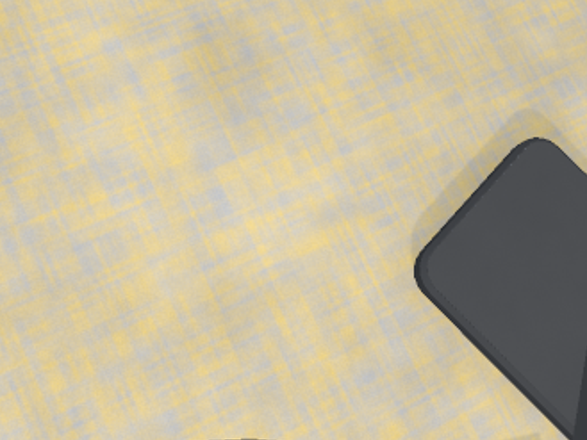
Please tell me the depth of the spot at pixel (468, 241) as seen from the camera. 259 mm
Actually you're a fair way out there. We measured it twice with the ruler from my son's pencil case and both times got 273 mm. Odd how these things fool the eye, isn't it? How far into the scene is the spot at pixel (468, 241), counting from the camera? 273 mm
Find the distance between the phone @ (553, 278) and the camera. 278 mm
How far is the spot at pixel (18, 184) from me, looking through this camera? 246 mm
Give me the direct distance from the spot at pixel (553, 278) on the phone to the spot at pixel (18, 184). 189 mm
